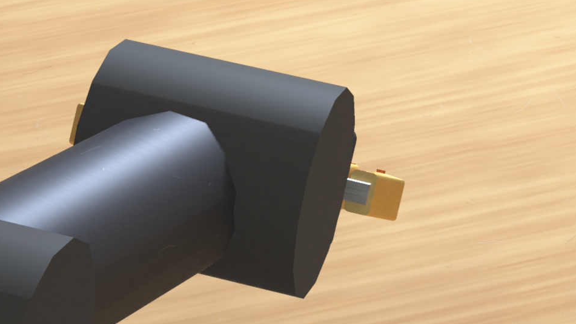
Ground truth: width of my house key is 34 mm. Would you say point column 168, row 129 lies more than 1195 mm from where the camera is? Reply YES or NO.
NO
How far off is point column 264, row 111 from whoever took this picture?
818 mm
